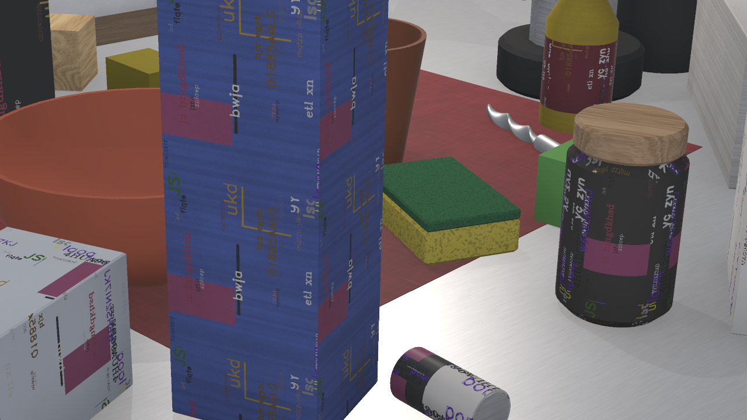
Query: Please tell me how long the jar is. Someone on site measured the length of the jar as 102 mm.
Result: 102 mm
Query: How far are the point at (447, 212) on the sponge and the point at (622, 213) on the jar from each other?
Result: 111 mm
